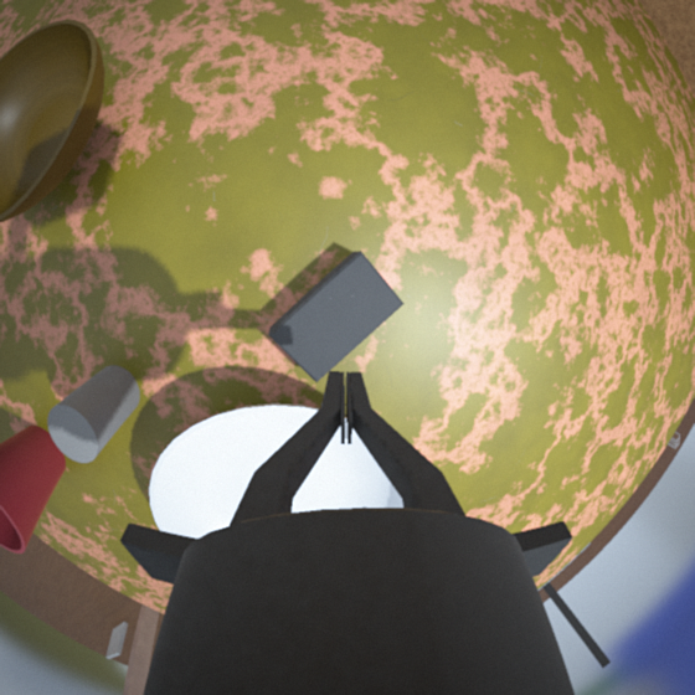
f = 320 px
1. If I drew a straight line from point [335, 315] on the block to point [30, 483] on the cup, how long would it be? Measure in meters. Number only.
0.237
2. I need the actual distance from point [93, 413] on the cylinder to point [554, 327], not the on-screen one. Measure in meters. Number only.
0.316
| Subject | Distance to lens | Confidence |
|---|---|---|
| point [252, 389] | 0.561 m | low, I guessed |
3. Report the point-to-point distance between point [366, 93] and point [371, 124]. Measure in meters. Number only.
0.023
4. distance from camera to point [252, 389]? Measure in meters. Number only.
0.19
